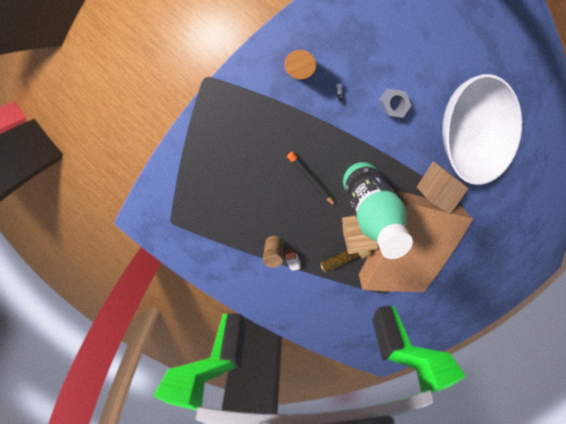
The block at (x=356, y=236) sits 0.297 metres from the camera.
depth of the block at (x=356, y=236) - 0.297 metres
